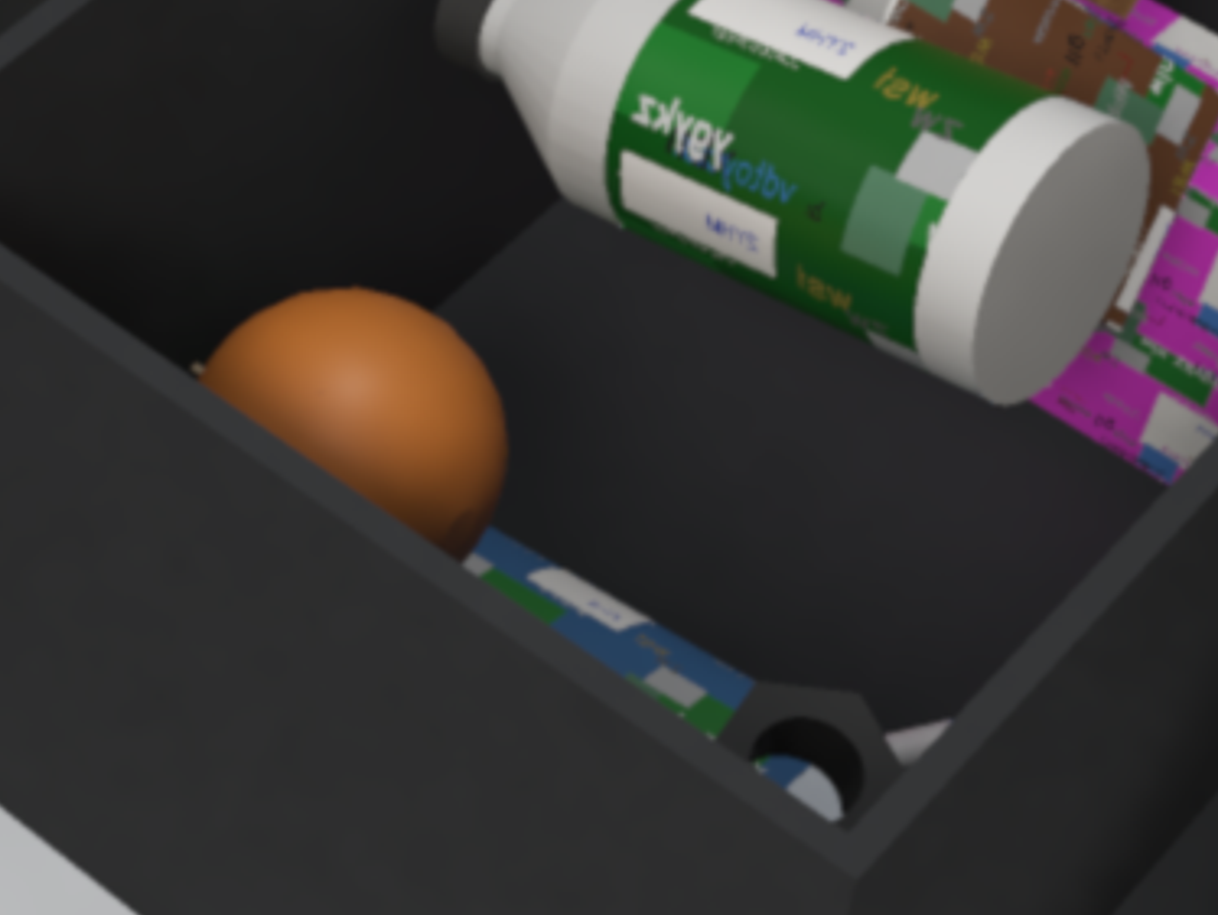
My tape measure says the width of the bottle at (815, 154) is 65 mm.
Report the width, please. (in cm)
6.5 centimetres
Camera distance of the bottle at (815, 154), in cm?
74.2 centimetres
